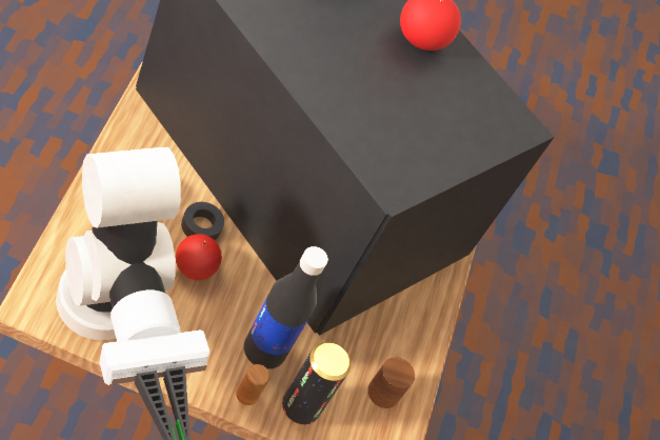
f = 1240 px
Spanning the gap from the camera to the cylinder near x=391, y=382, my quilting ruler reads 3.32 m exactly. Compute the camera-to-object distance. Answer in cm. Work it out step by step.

Depth: about 332.0 cm, as given
So the depth is 332.0 cm.
